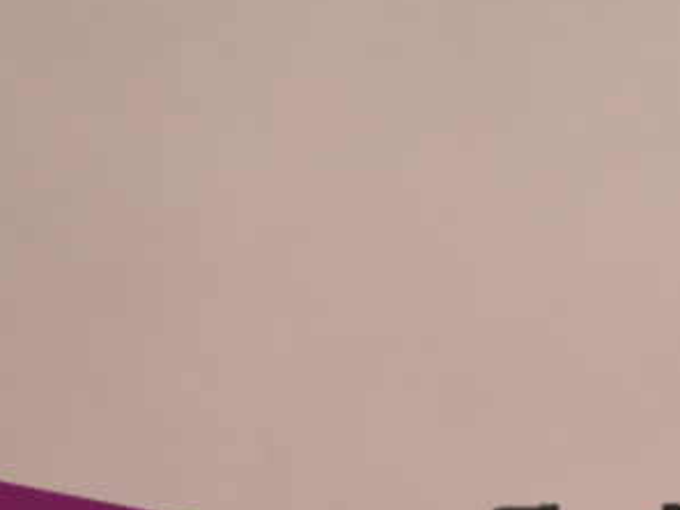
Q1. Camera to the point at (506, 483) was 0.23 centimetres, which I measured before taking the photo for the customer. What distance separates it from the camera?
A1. 0.23 centimetres can't be right. It looks like about 40.5 centimetres.

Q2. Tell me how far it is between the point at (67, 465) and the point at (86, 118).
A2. About 11.8 centimetres.

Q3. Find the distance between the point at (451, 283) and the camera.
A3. The depth is 36.4 centimetres.

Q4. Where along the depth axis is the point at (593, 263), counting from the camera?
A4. The point at (593, 263) sits about 35.6 centimetres away.

